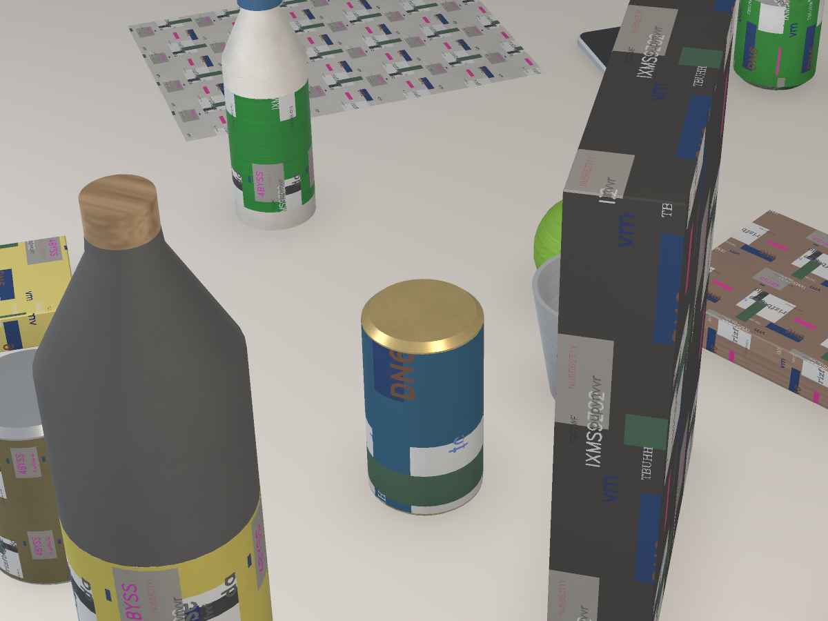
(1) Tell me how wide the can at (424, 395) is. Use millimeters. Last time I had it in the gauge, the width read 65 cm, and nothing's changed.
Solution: It looks closer to 65 mm, so I'd double-check that 65 cm.
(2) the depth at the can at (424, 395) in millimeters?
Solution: 918 mm
